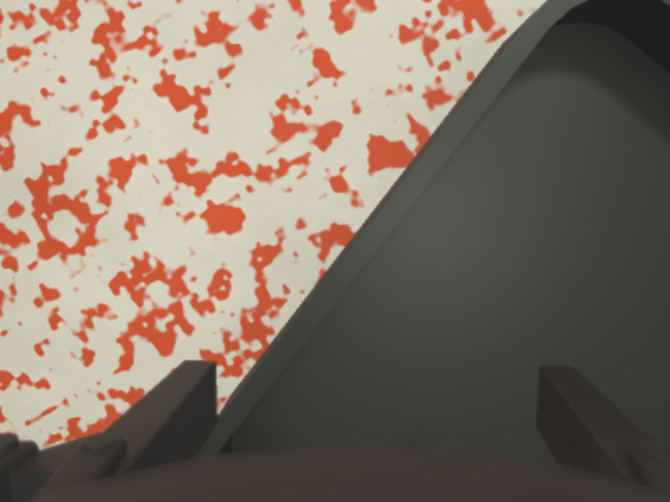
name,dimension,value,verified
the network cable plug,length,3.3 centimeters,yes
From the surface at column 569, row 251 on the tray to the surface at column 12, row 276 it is 22 centimeters.
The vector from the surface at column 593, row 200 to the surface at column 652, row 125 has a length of 4 centimeters.
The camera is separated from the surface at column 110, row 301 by 25 centimeters.
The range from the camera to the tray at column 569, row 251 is 23 centimeters.
